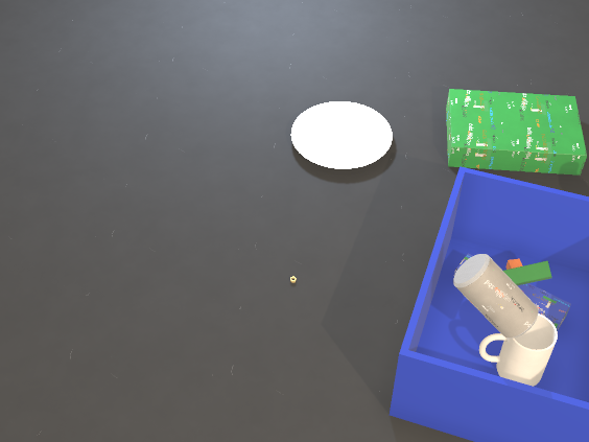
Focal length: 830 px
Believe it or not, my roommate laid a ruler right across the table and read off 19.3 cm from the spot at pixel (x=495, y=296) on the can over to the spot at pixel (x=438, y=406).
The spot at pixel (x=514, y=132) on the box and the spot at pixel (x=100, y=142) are 87.4 cm apart.
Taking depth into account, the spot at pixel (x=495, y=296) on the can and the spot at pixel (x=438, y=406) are 19.3 cm apart.
